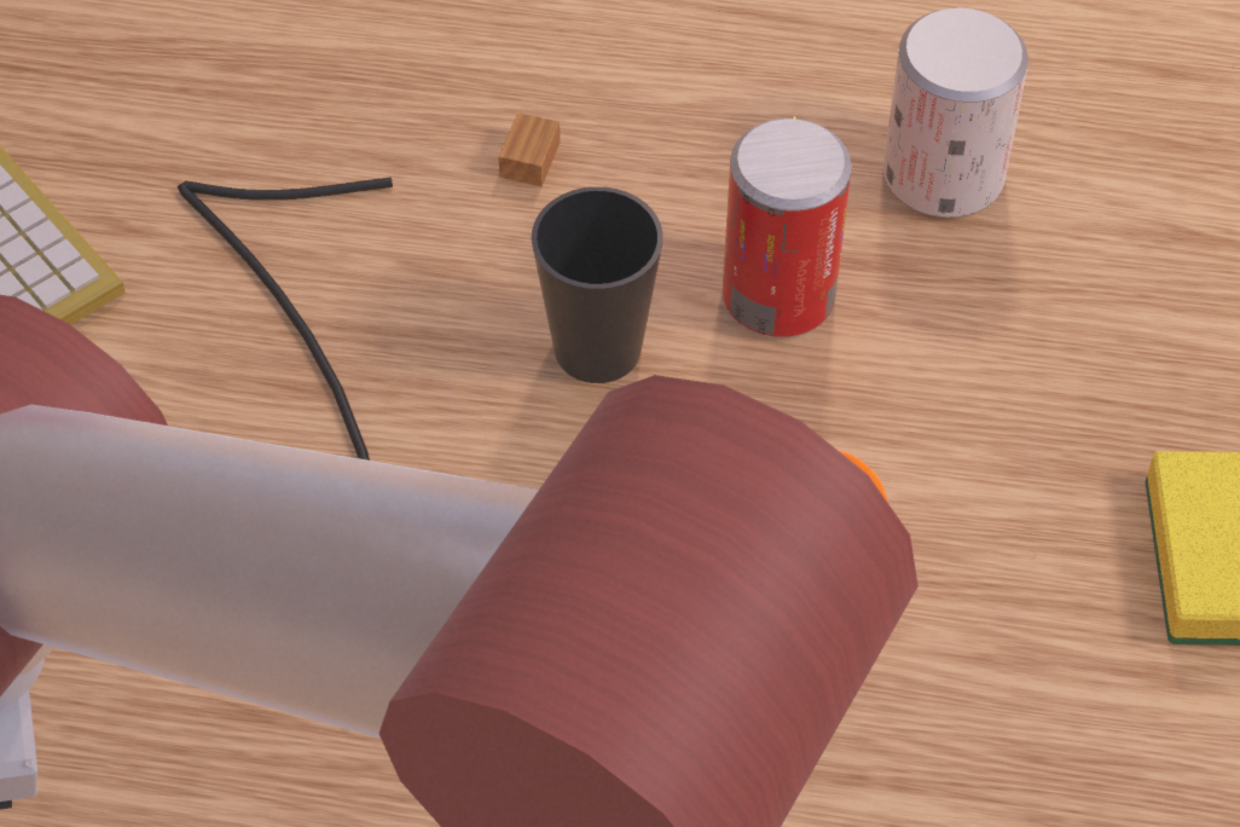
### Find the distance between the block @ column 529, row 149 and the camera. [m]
approx. 1.45 meters

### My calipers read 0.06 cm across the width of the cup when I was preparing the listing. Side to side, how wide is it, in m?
About 0.06 meters, going by the photo. Is 0.06 cm a typo?

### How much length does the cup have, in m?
approx. 0.11 meters

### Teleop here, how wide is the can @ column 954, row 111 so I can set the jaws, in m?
approx. 0.07 meters

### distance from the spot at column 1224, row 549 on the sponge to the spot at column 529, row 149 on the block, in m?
approx. 0.47 meters

